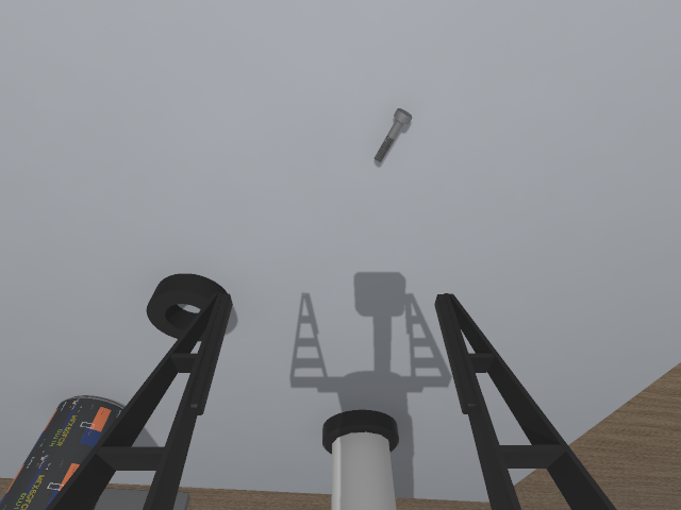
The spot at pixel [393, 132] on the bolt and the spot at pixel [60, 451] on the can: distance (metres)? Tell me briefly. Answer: Roughly 0.406 m in a straight line.
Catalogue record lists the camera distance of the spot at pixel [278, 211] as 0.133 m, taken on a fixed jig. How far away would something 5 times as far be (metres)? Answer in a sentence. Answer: It works out to 0.665 m.
